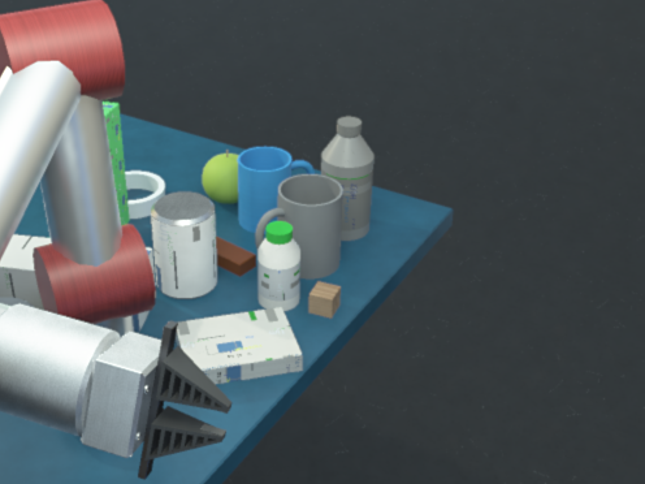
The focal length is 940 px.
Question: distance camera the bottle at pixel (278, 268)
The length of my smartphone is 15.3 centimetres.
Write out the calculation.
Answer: Physical span ≈ 10.0 cm
Edges: (278, 221), (278, 306)
Apparent span = 306 − 221 = 85 px
Depth = focal length × physical span ÷ apparent span = 940 × 10.0 ÷ 85 = 110.6 cm
